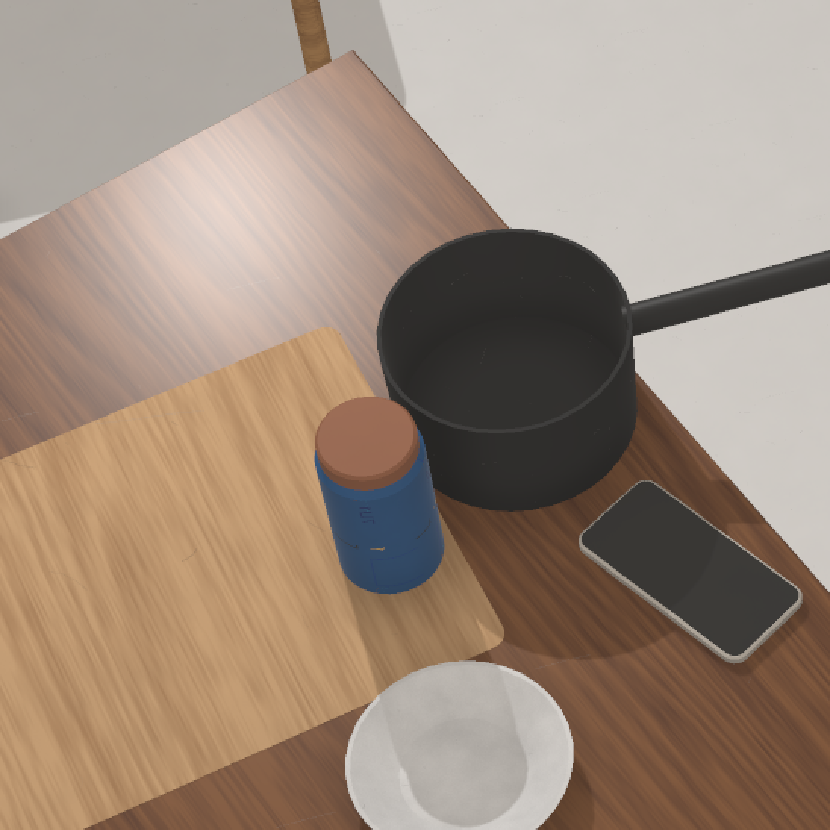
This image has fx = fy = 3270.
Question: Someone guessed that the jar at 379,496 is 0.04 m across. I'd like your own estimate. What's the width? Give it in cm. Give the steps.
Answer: Distance from the camera ≈ 209.3 cm
Edge pixels: (325, 508), (431, 482)
Span in the image = √((431 − 325)² + (508 − 482)²) = 109 px
True span = distance from the camera × span in the image ÷ focal length = 209.3 × 109 ÷ 3270 = 7.0 cm
